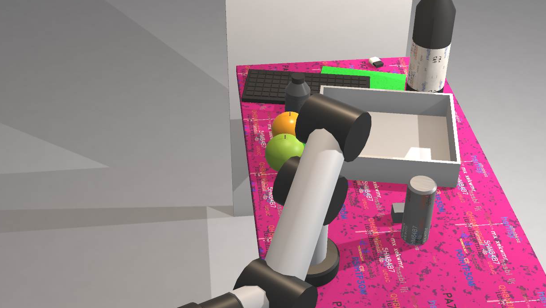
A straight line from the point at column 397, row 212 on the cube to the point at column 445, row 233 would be 0.3 feet long.
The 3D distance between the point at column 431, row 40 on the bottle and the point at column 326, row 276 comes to 2.1 feet.
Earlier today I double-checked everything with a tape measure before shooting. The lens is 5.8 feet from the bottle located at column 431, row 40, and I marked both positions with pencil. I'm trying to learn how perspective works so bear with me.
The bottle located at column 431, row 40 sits 5.8 feet from the camera.
